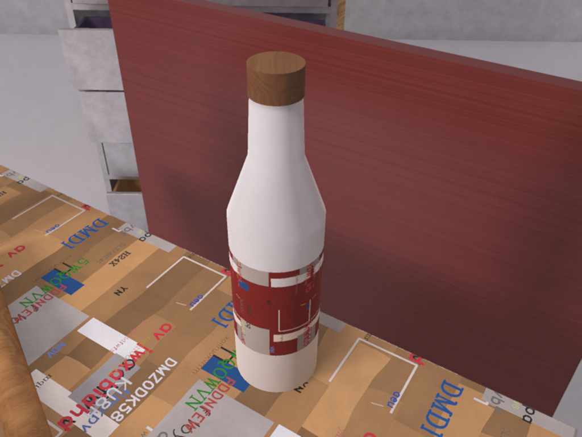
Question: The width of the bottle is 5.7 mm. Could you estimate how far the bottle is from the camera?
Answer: Depth: 31.5 cm.

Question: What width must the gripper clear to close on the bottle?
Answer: I think there's been a mix-up: it looks like 5.7 cm, not 5.7 mm.

